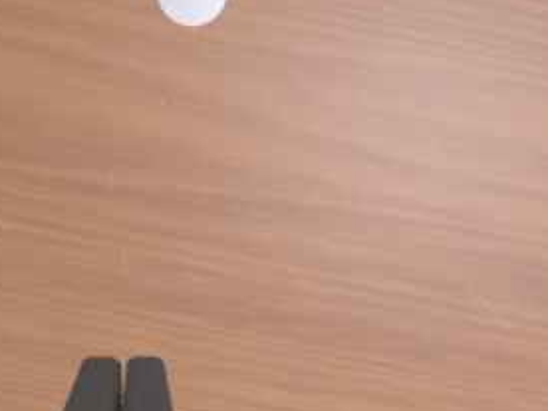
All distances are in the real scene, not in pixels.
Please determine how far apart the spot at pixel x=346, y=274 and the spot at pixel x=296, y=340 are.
about 3.5 centimeters

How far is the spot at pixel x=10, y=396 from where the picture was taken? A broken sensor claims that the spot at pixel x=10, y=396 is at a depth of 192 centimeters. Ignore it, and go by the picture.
about 31.4 centimeters

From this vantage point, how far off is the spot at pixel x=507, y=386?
about 34.5 centimeters

